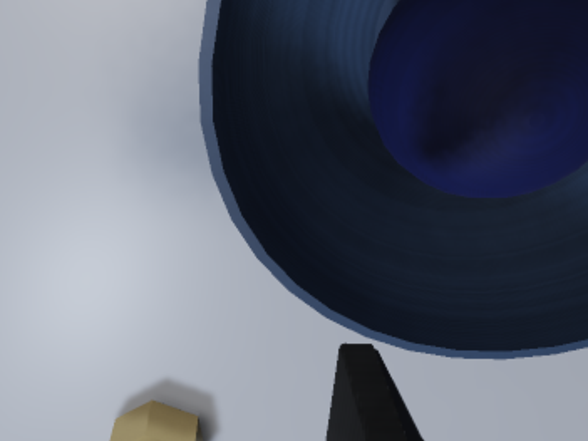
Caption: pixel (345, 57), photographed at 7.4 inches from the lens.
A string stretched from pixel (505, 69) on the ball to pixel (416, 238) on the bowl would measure 3 inches.
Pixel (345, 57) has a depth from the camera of 7.4 inches.
